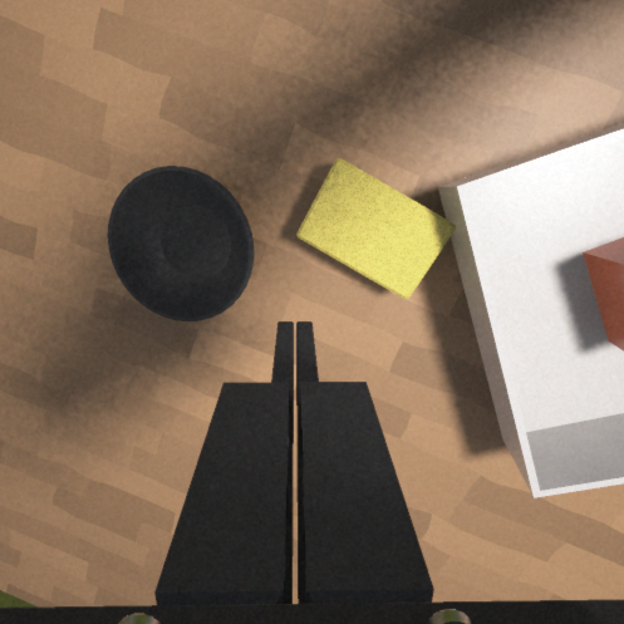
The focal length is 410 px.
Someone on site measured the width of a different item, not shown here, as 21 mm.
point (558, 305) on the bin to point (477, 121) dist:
140 mm
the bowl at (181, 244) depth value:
323 mm
